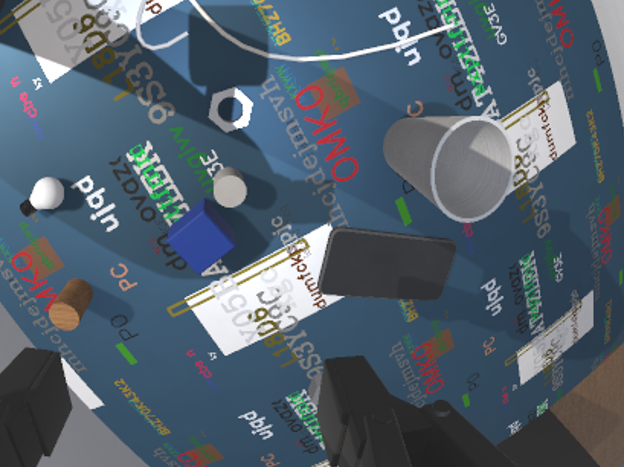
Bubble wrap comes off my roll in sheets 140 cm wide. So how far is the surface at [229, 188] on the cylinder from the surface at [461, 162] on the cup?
Approximately 19.4 cm

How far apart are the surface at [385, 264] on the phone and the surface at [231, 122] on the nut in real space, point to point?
Approximately 19.8 cm

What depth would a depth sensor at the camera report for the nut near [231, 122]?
Approximately 31.1 cm

